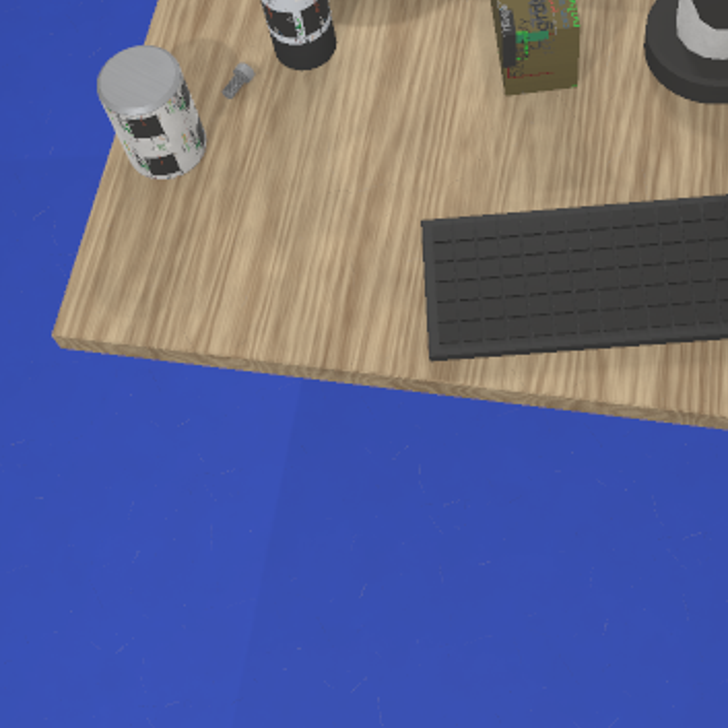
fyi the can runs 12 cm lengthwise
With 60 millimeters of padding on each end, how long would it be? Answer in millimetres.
240 millimeters
